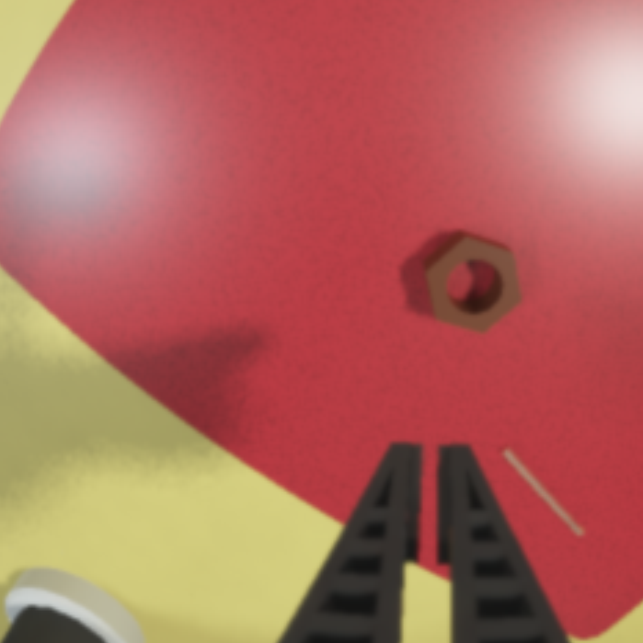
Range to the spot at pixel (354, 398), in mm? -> It's 229 mm away.
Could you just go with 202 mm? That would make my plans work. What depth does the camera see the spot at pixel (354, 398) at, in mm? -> 229 mm or so.
